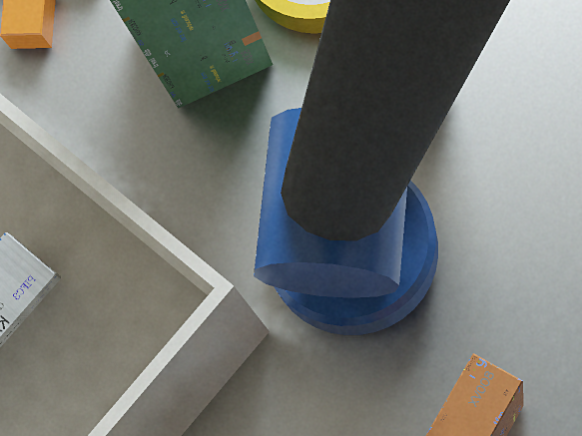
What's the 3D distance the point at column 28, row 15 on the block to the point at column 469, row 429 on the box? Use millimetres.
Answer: 400 mm
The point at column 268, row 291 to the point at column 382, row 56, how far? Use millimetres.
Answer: 413 mm
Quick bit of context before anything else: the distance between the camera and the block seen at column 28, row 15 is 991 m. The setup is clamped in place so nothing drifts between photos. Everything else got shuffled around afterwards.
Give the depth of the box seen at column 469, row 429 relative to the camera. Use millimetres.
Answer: 814 mm
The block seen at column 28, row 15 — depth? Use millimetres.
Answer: 991 m can't be right. It looks like about 991 mm.
